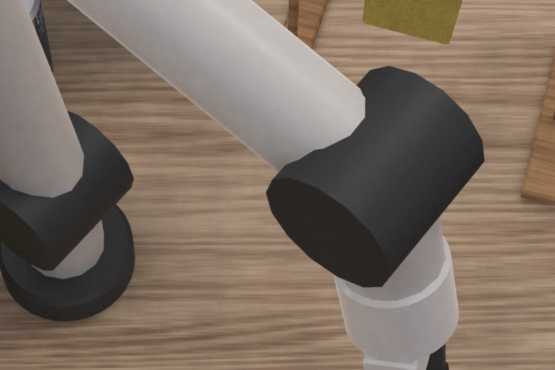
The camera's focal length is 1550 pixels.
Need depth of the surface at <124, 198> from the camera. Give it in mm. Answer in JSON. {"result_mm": 1302}
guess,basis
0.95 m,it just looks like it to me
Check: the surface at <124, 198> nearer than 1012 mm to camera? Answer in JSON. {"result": false}
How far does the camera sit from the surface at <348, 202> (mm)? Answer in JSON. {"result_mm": 798}
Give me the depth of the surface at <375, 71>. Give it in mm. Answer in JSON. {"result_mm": 857}
